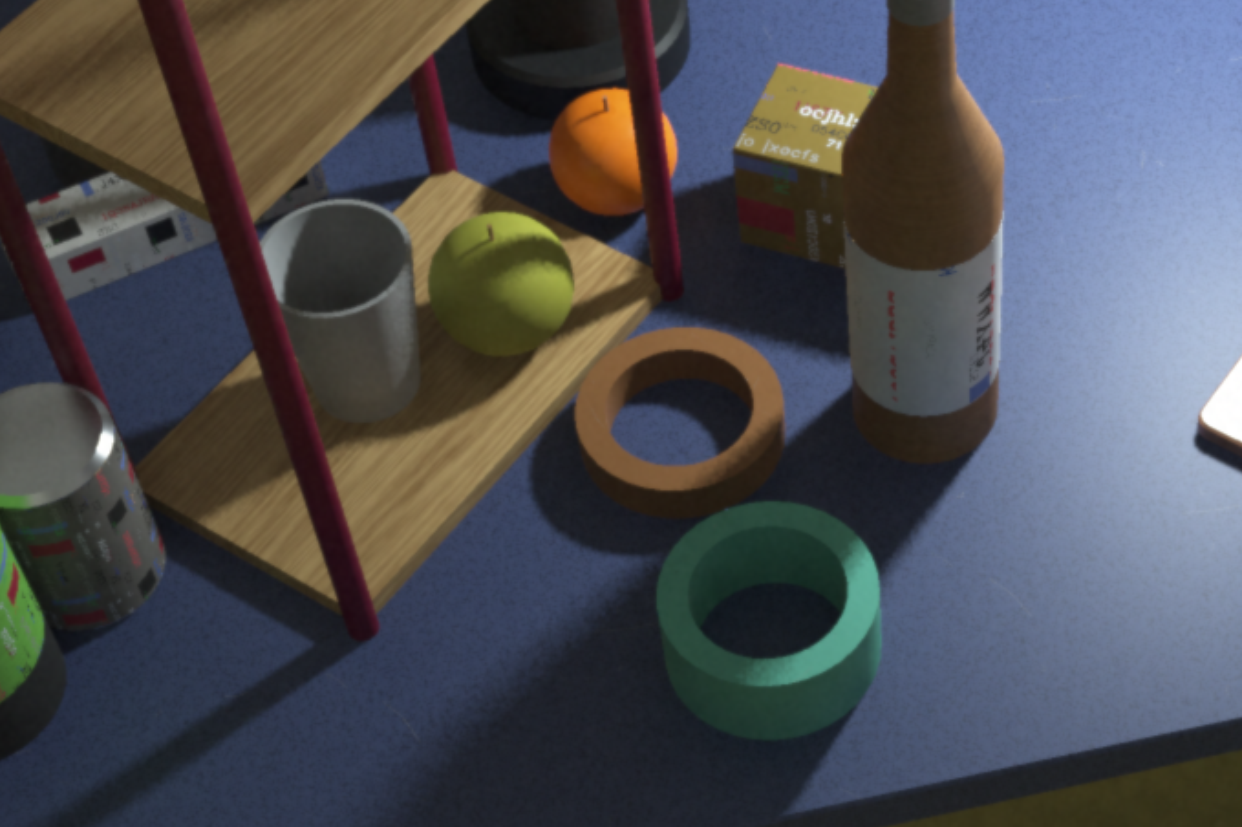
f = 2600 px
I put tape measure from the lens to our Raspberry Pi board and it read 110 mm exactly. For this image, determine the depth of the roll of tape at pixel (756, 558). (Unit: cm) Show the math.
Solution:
Actual size ≈ 10.2 cm
Edge pixels: (661, 626), (879, 615)
Apparent size = √((879 − 661)² + (626 − 615)²) = 218 px
Distance from the camera = focal length × actual size / apparent size = 2600 × 10.2 / 218 = 121.7 cm
